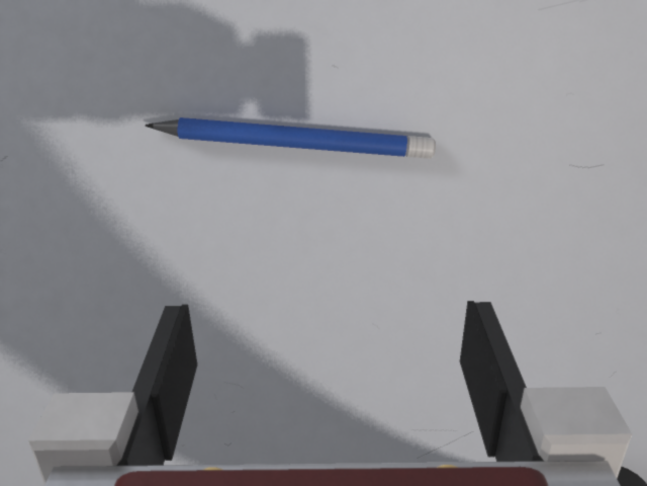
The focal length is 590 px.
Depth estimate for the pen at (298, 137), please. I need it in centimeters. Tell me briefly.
Maybe 22.6 centimetres.
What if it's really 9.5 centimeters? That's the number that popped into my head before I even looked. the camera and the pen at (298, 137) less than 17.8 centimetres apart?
No.
